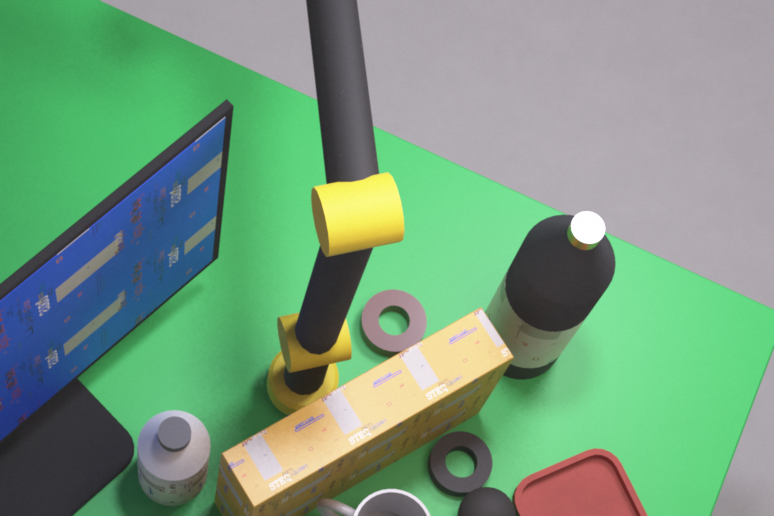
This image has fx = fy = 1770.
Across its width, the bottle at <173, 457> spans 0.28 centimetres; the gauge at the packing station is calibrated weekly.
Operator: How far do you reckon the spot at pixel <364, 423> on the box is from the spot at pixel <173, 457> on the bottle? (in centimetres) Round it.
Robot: Approximately 18 centimetres
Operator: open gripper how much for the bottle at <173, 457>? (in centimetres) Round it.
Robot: It looks closer to 7 centimetres, so I'd double-check that 0.28 centimetres.
